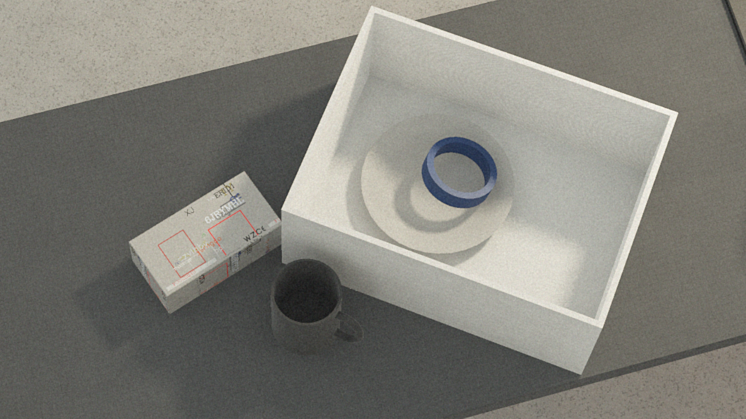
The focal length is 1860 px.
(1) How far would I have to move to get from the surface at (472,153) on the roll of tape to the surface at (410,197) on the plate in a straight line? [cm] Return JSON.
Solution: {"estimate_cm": 10}
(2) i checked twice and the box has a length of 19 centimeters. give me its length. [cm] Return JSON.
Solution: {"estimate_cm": 19}
